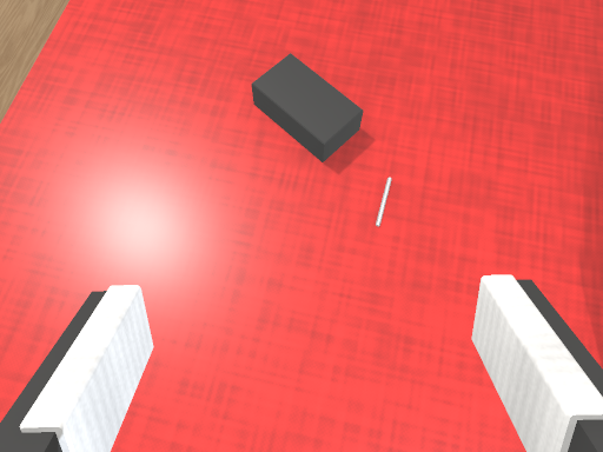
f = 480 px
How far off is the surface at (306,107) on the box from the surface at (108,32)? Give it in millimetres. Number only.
204
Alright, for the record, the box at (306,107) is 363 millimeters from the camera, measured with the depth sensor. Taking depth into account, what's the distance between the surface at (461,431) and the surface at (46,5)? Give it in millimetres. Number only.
880
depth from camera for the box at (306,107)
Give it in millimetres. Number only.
363
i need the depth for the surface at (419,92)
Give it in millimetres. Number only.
403
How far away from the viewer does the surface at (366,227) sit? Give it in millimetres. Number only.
355
